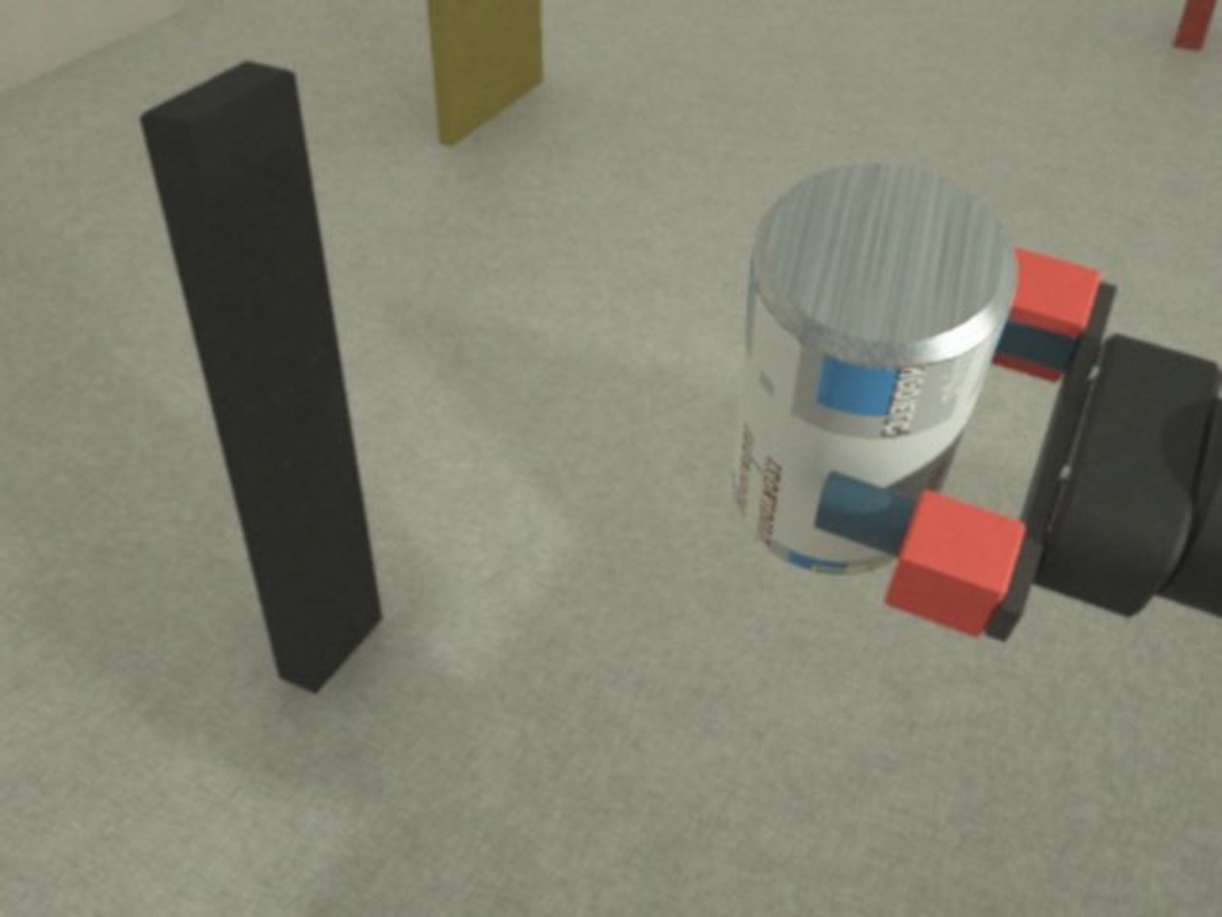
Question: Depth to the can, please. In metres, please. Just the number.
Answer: 0.289

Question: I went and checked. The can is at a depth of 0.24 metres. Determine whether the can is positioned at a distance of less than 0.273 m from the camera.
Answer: yes

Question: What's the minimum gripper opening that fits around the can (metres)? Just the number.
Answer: 0.053

